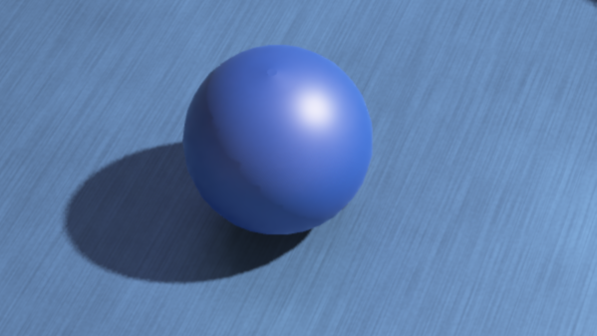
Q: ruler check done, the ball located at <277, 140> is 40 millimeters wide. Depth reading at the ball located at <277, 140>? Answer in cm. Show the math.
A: Physical span ≈ 4.0 cm (given)
Edges: (182, 139), (371, 139)
Apparent span = 371 − 182 = 189 px
Focal length ≈ 1580 px
Depth = focal length × physical span ÷ apparent span = 1580 × 4.0 ÷ 189 = 33.4 cm
